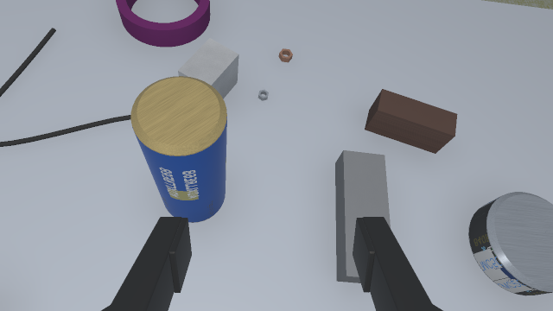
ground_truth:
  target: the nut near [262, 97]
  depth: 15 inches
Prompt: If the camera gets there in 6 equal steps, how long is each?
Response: That comes to 2.5 inches.

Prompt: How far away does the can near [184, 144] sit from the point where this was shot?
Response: The camera is 7.9 inches from the can near [184, 144].

